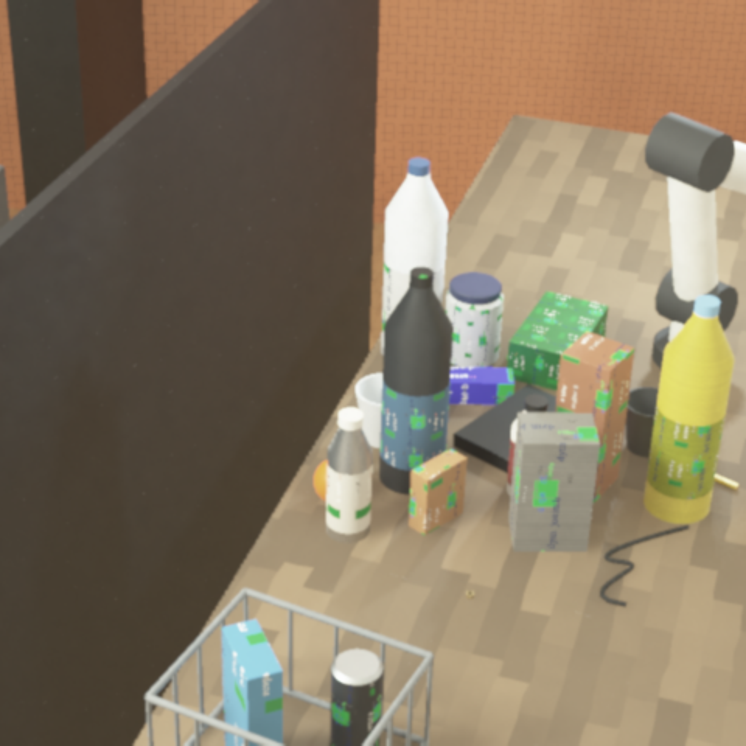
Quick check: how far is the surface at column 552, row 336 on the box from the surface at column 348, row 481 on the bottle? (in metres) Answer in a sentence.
A straight line from the surface at column 552, row 336 on the box to the surface at column 348, row 481 on the bottle would be 0.51m long.
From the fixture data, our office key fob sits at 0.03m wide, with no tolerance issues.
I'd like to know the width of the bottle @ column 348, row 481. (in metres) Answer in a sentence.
Edge to edge, the bottle @ column 348, row 481 spans 0.05m.
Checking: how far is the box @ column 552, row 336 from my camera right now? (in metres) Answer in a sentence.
The range from the camera to the box @ column 552, row 336 is 2.41m.
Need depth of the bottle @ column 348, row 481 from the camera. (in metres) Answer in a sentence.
In camera coordinates, the bottle @ column 348, row 481 has a depth of 2.02m.
